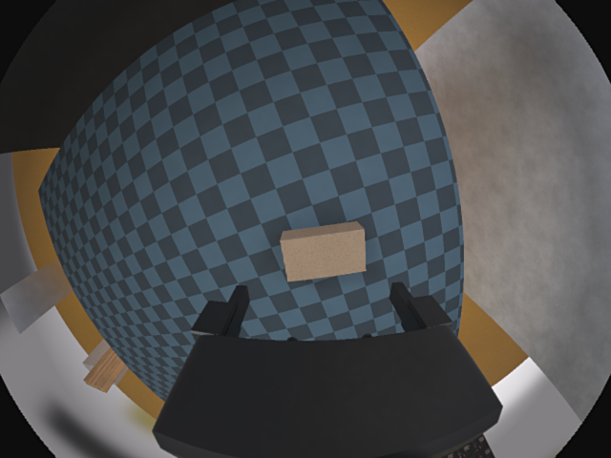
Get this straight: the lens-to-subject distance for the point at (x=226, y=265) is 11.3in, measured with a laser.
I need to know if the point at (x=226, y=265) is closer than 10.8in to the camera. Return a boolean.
False
